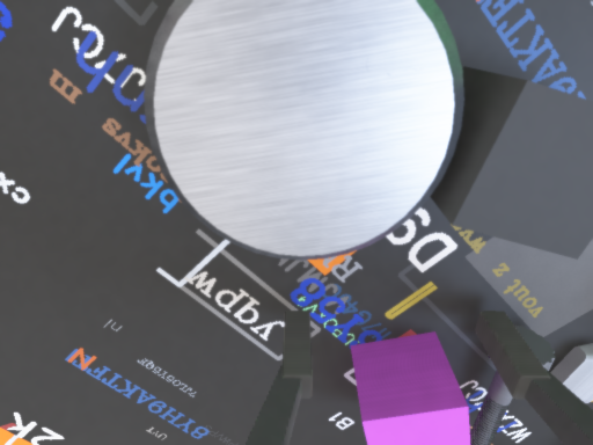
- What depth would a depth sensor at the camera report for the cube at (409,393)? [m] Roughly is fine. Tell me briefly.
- The depth of the cube at (409,393) is 0.15 meters.
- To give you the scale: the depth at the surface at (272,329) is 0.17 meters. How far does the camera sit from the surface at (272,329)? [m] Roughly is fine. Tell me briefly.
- The surface at (272,329) sits 0.17 meters from the camera.
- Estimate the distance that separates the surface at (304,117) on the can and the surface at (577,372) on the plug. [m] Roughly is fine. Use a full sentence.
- The Euclidean distance from the surface at (304,117) on the can to the surface at (577,372) on the plug measures 0.17 meters.
